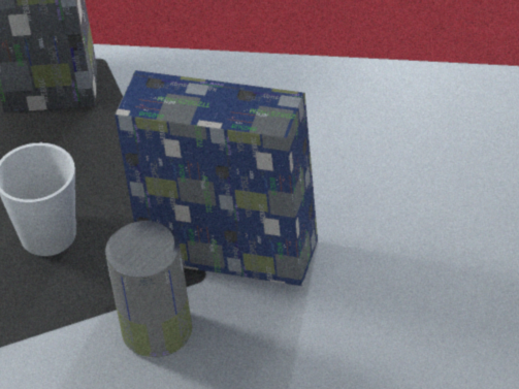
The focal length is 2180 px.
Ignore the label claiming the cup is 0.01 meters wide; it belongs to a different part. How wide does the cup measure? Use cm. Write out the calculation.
Distance from the camera ≈ 205.5 cm
Opposite edges: (2, 199), (74, 199)
Span in pixels = 74 − 2 = 72 px
True span = distance from the camera × span in pixels / focal length = 205.5 × 72 / 2180 = 6.8 cm
